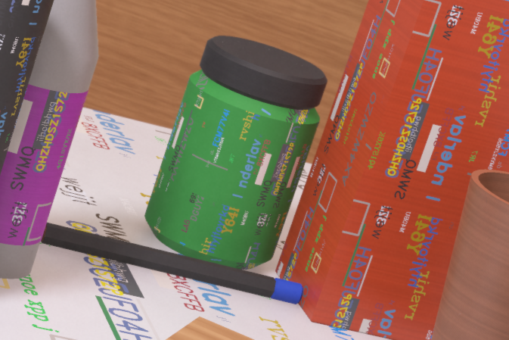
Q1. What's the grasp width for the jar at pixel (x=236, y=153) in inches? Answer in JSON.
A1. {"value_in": 2.4}

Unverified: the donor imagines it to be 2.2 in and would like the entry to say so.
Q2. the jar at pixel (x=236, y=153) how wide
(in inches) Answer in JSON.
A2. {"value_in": 2.4}

